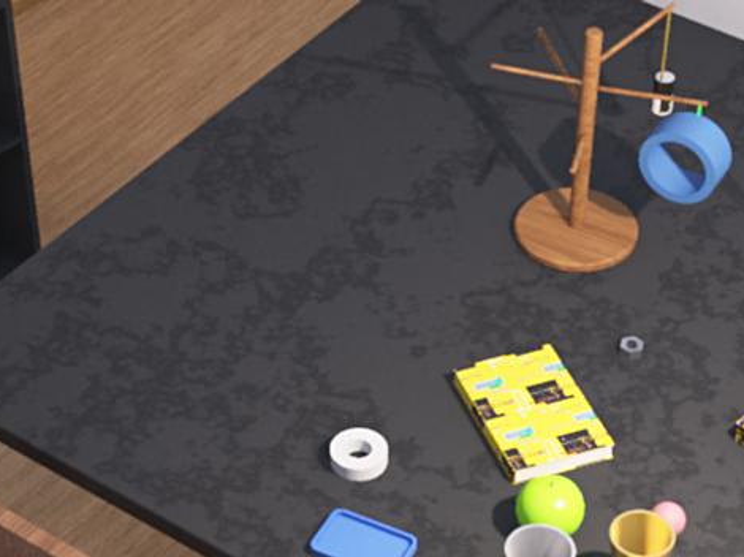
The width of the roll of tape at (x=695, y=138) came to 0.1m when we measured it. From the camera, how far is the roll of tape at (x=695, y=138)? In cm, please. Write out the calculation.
Actual size ≈ 10.0 cm, as given
Opposite edges: (652, 133), (718, 182)
Apparent size = √((718 − 652)² + (182 − 133)²) = 82 px
Focal length ≈ 2240 px
Depth = focal length × actual size ÷ apparent size = 2240 × 10.0 ÷ 82 = 273.2 cm
